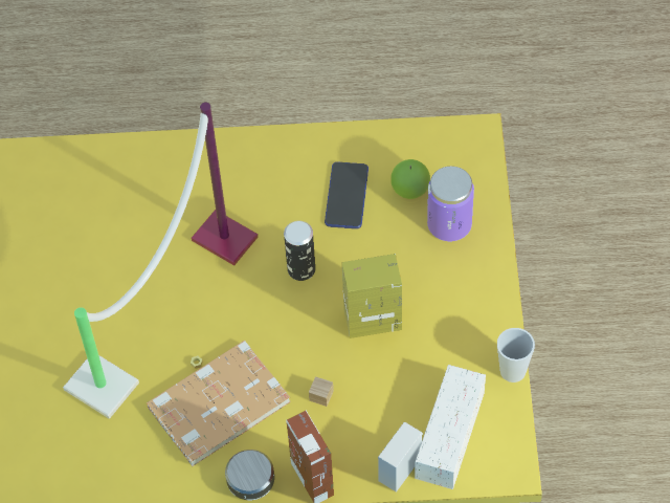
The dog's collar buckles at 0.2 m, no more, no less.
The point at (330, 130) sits 3.7 m from the camera.
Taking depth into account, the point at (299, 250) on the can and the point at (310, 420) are 0.38 m apart.
